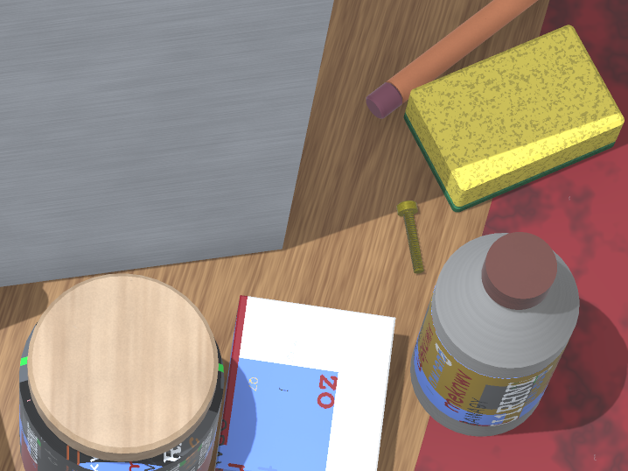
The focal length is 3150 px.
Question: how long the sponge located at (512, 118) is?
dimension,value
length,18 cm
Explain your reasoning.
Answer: True size ≈ 18.0 cm (from the question)
Answer: 18.0 cm
